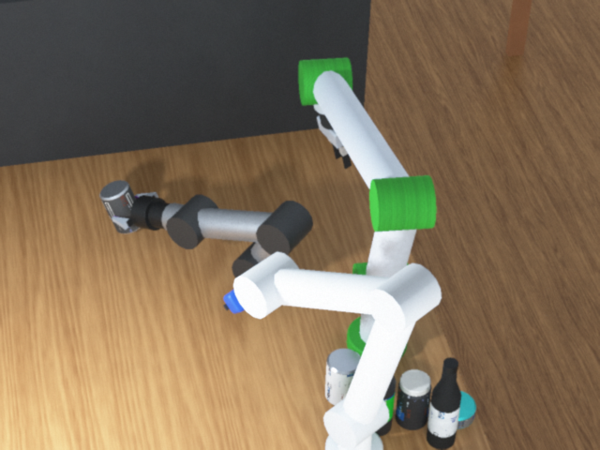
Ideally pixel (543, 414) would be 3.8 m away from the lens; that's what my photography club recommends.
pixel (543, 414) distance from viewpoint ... 4.26 m.
